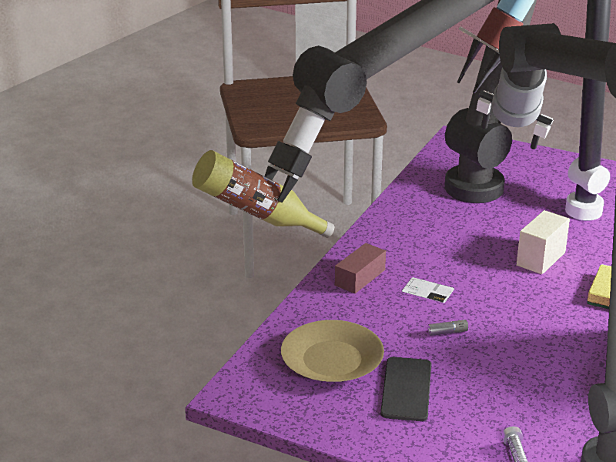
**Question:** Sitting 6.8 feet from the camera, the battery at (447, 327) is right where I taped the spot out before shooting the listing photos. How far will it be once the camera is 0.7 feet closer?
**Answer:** 6.1 feet

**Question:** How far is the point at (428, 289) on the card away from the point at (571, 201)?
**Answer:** about 1.4 feet

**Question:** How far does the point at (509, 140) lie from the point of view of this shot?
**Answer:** about 8.1 feet

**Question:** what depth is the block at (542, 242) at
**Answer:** about 7.3 feet

